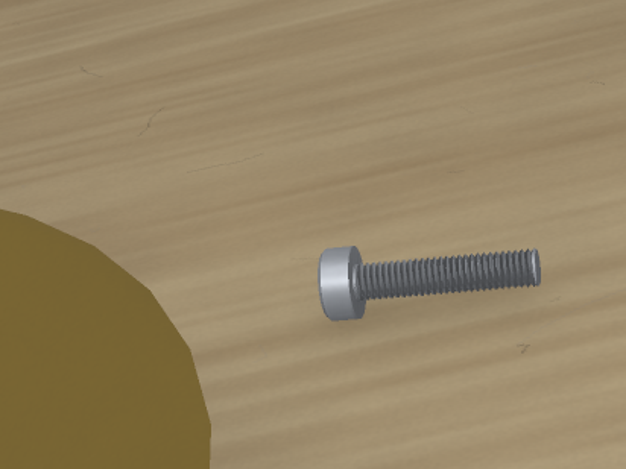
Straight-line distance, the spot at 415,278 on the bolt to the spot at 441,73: 7.1 cm.
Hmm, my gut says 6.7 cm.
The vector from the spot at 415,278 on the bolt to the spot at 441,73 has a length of 7.1 cm.
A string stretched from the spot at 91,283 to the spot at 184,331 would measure 2.8 cm.
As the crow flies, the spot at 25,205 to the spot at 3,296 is 6.1 cm.
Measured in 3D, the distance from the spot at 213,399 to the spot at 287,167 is 6 cm.
